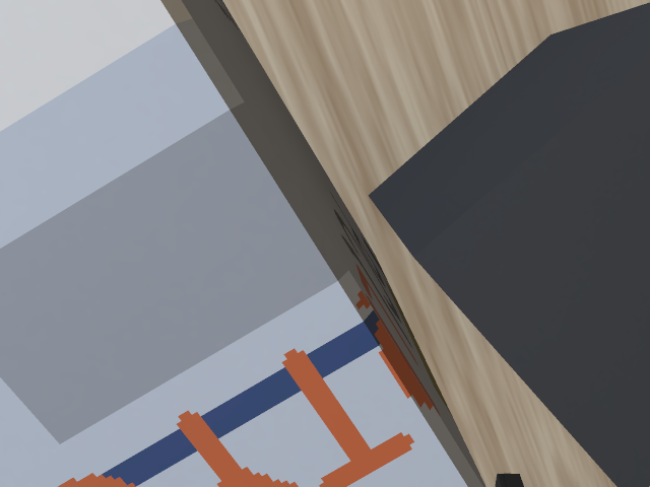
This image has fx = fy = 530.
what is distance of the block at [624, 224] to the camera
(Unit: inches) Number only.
2.2
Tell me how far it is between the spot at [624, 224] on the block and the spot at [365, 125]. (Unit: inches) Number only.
2
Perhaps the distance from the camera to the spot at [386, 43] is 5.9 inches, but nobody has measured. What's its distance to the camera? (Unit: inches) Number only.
3.6
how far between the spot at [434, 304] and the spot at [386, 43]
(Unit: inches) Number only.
2
